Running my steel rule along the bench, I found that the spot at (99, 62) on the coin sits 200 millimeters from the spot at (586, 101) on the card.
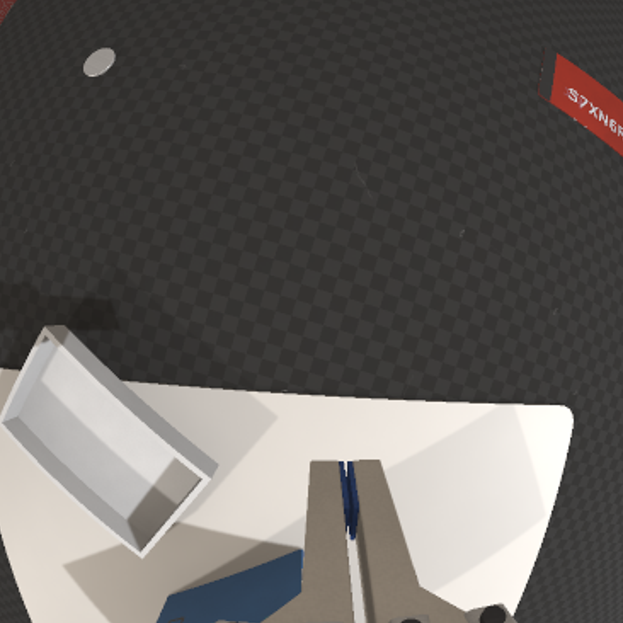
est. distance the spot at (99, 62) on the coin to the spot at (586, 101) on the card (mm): 200
